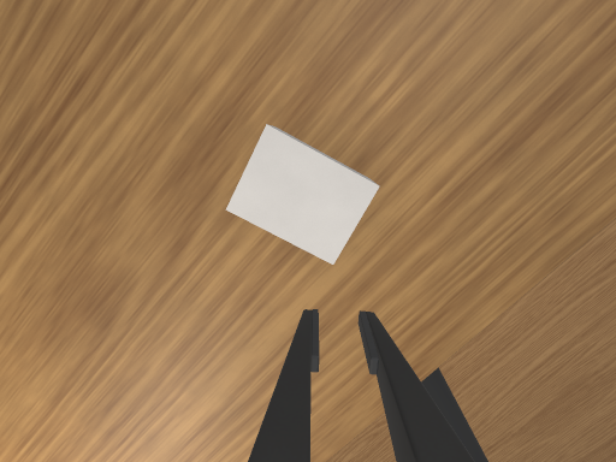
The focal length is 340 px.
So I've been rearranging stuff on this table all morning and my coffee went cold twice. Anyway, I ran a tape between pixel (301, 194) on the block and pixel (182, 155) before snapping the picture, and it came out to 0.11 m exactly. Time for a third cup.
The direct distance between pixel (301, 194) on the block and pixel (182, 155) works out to 0.11 m.
